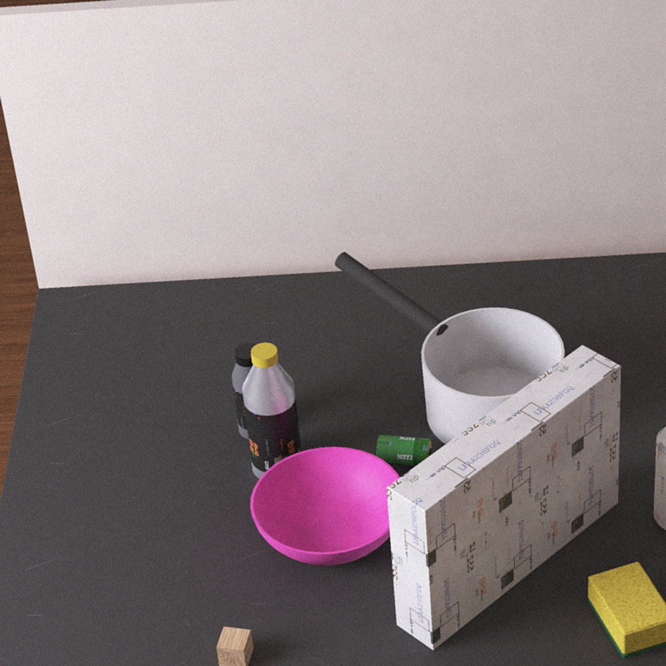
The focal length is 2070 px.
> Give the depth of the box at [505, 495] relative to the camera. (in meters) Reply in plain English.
2.2 metres.
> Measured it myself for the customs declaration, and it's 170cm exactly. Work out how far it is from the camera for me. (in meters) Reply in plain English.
That's given as 1.7 metres.
